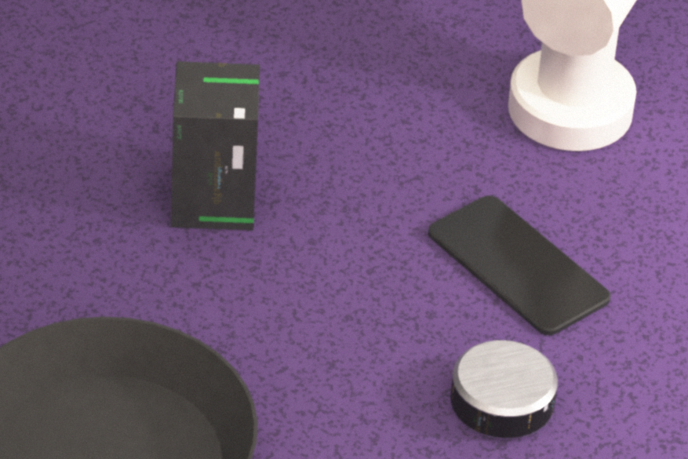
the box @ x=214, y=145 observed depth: 2.5 metres
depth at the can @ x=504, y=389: 2.4 metres
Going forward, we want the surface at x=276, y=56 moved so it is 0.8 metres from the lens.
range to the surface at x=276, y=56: 2.8 metres
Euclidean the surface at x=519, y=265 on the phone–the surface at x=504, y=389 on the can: 0.2 metres
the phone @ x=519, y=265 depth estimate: 2.6 metres
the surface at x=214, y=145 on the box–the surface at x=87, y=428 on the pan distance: 0.3 metres
